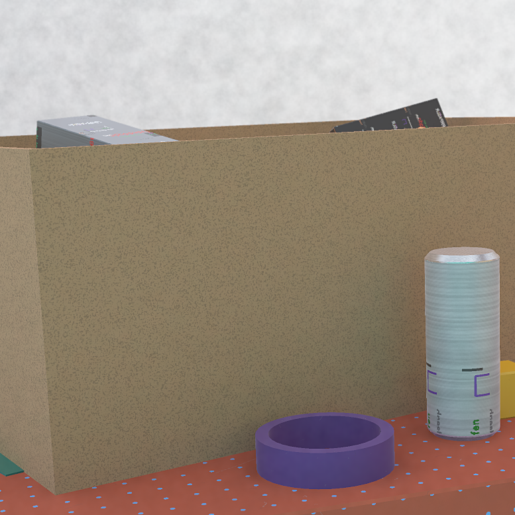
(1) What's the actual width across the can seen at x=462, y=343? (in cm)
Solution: 5cm
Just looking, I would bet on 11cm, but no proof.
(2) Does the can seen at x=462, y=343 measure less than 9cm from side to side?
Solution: yes
